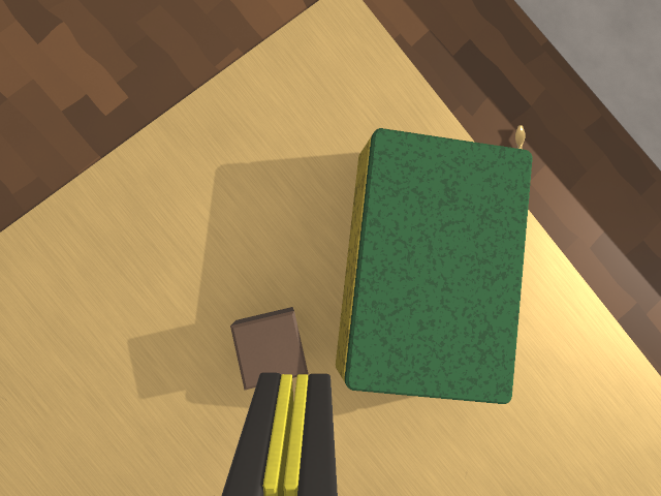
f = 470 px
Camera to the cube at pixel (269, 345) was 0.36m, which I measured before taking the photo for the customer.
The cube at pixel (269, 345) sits 0.36m from the camera.
